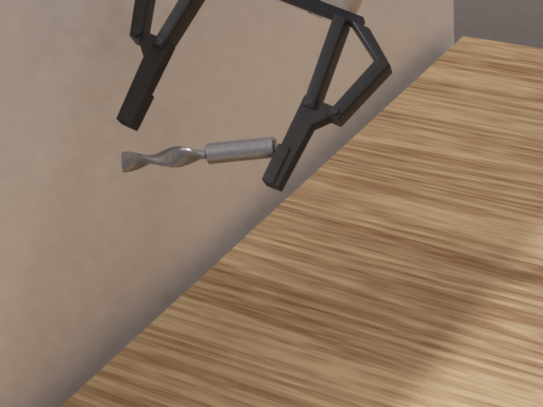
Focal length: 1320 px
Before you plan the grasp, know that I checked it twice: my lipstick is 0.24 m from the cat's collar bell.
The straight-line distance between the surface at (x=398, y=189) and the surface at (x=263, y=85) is 0.13 m.
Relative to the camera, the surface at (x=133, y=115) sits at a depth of 0.743 m.
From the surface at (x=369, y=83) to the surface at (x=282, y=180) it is 0.071 m.
